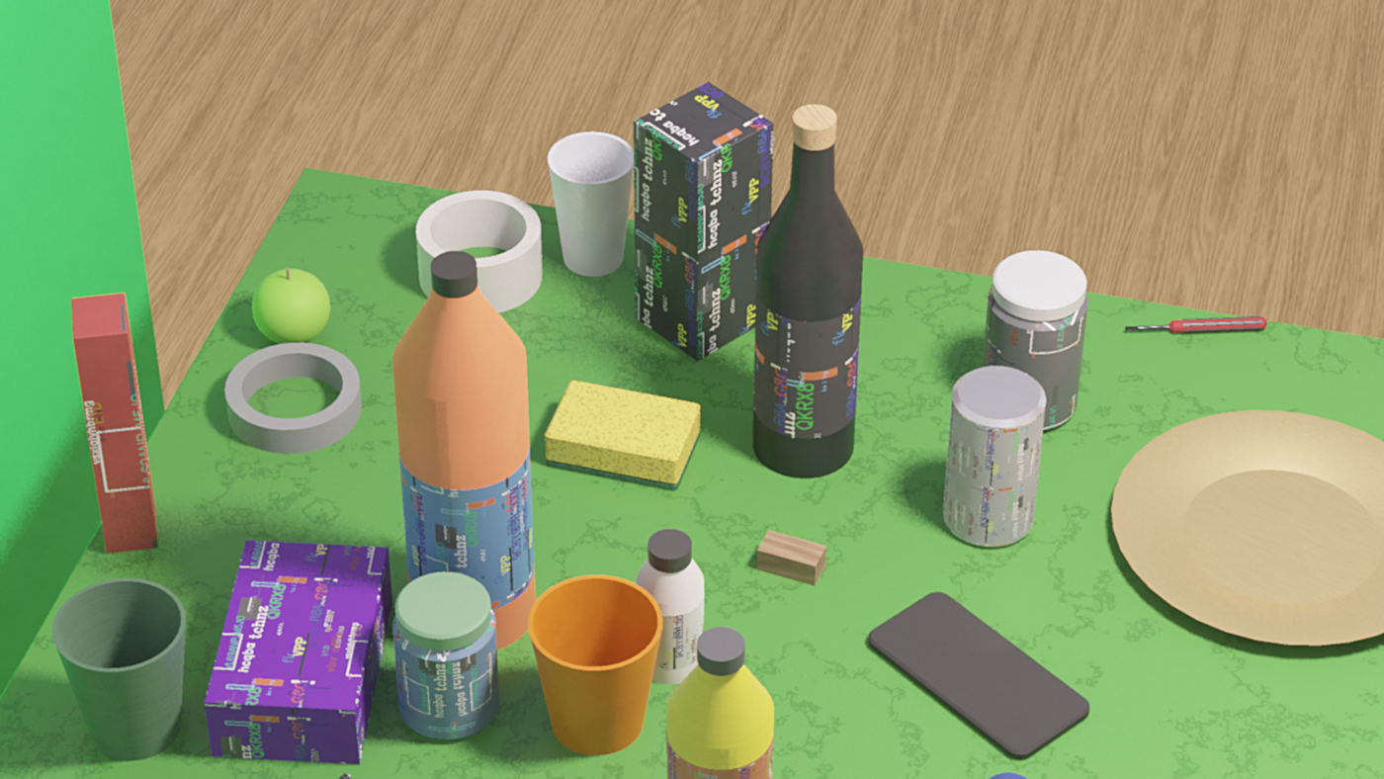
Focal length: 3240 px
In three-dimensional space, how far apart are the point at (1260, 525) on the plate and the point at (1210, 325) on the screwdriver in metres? About 0.22 m, straight-line.
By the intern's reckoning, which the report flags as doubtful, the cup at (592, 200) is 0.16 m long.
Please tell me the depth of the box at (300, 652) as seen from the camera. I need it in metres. Around 2.18 m.
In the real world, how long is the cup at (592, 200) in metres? Roughly 0.11 m.
